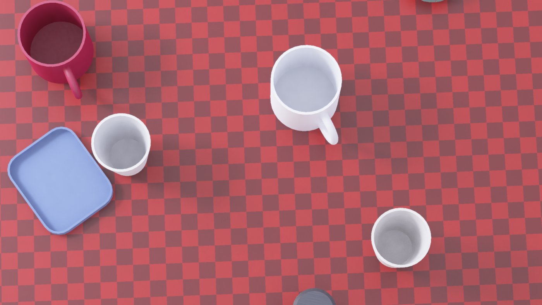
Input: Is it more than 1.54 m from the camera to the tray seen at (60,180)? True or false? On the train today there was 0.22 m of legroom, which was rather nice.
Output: True.
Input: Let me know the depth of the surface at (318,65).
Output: 2.21 m or so.
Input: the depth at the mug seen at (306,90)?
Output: Depth: 2.23 m.
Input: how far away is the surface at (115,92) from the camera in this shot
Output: 2.23 m, roughly.
